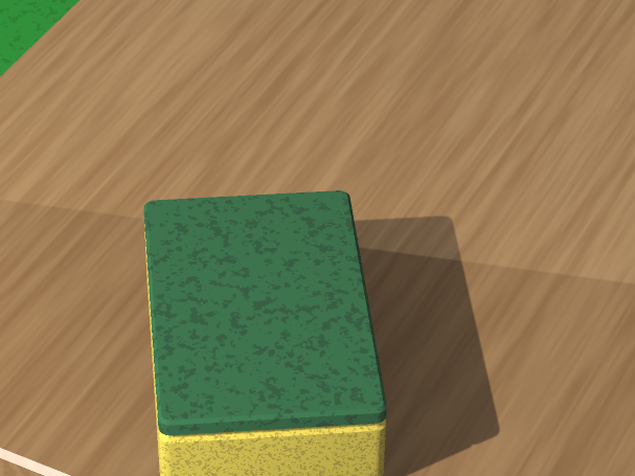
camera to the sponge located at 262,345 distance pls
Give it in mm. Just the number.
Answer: 671
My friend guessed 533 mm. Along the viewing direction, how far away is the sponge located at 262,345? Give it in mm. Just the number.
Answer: 671
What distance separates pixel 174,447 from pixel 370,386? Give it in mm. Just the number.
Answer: 58
